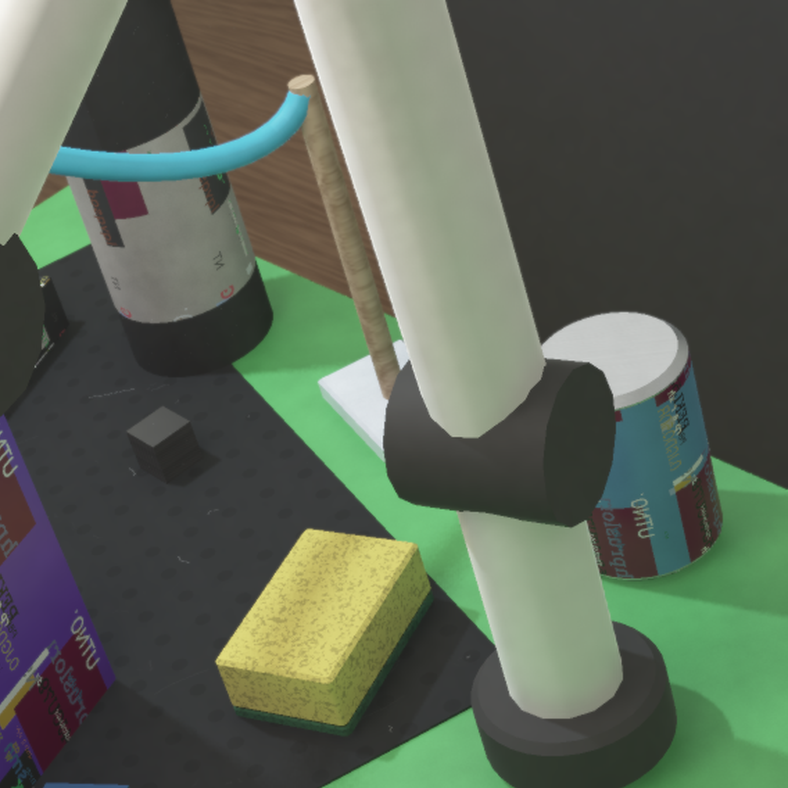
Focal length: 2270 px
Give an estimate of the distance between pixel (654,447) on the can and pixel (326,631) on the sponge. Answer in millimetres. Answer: Roughly 172 millimeters in a straight line.
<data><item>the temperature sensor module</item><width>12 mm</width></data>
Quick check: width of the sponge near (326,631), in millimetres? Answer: I'd put it at 71 millimeters.
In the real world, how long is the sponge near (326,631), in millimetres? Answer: It's 105 millimeters long.
